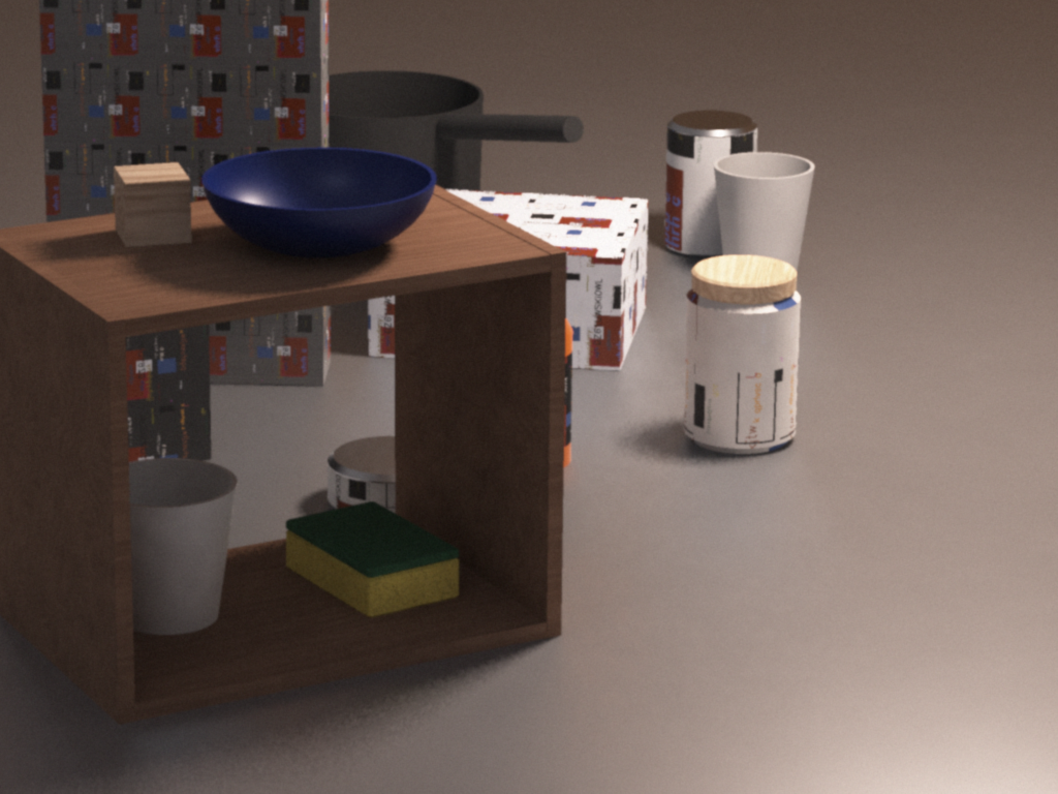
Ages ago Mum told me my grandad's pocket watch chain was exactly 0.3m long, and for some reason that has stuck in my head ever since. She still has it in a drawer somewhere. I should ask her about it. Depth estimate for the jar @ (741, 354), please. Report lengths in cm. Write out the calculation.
Real size ≈ 13.9 cm
Endpoints: (739, 453), (744, 256)
Size in the image = sqrt((744 - 739)^2 + (453 - 256)^2) = 197 px
Focal length ≈ 3680 px
Depth = focal length * real size / size in the image = 3680 * 13.9 / 197 = 259.7 cm
